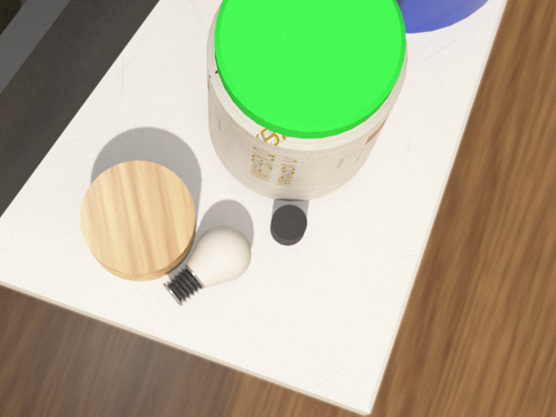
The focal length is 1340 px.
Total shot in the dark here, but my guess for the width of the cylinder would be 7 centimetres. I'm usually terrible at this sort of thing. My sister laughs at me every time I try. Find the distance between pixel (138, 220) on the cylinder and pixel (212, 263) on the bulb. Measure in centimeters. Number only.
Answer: 3.8
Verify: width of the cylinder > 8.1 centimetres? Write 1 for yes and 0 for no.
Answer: 0
